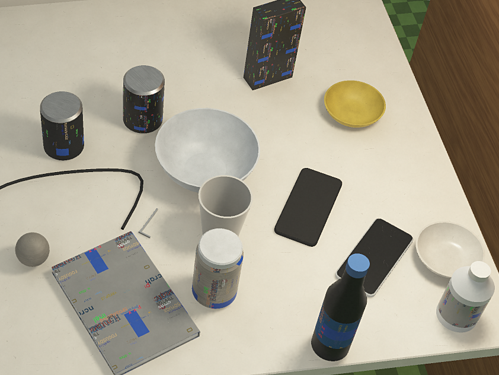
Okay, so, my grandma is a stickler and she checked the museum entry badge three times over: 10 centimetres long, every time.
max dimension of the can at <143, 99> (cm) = 12
